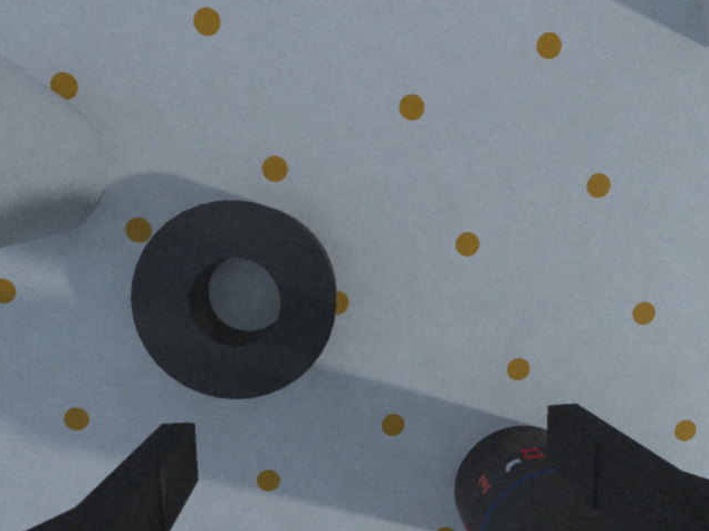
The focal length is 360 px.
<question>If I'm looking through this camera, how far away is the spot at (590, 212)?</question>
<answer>Around 14.7 cm.</answer>
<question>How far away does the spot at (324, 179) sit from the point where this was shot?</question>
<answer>14.1 cm, roughly.</answer>
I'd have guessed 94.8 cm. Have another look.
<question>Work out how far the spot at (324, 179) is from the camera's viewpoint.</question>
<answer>14.1 cm.</answer>
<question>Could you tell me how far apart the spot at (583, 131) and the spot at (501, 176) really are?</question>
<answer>Roughly 3.8 cm.</answer>
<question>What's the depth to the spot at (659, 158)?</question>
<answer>14.6 cm.</answer>
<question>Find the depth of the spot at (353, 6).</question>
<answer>Depth: 13.5 cm.</answer>
